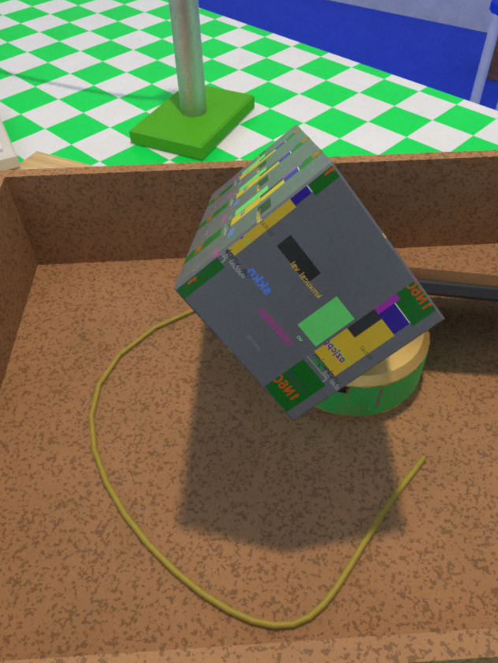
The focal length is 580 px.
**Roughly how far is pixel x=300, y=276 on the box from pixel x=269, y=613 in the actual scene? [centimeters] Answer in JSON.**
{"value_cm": 15.5}

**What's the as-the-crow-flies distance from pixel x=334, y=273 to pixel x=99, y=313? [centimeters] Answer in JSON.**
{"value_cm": 23}

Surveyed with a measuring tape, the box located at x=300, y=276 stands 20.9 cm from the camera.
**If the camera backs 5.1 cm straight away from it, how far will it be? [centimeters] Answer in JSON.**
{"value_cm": 26}

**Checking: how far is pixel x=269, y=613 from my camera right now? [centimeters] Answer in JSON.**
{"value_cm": 26.5}

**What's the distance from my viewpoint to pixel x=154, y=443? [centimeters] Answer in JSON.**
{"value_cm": 33}

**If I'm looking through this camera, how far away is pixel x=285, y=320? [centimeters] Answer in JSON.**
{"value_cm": 21.6}

